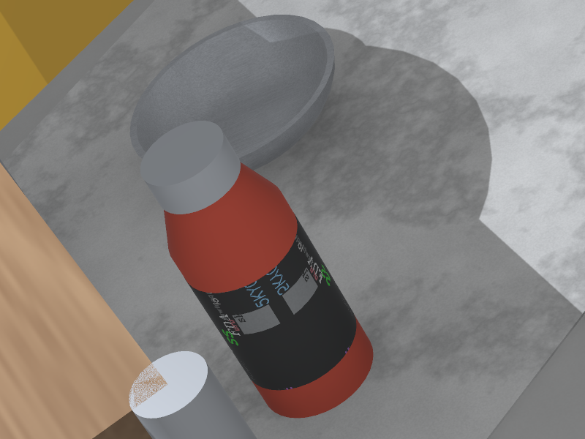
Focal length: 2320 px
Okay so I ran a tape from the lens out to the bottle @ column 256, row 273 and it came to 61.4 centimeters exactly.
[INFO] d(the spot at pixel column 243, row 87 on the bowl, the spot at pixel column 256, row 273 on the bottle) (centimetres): 16.7
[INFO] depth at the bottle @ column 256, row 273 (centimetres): 61.4
